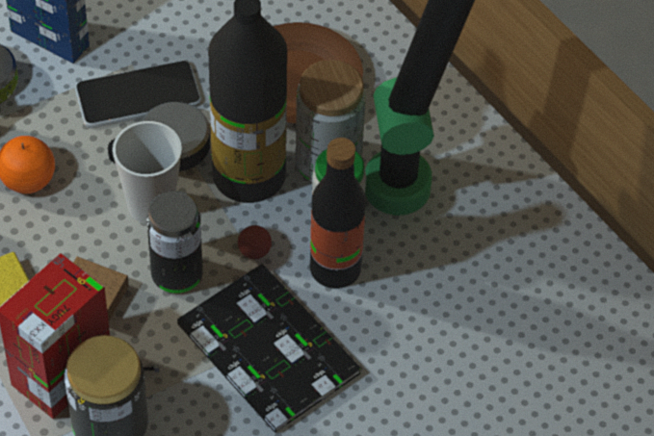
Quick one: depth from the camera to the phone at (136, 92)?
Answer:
8.7 feet
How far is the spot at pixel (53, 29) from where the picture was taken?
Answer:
8.7 feet
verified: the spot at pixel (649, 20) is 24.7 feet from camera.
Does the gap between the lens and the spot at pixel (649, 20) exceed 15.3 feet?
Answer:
yes
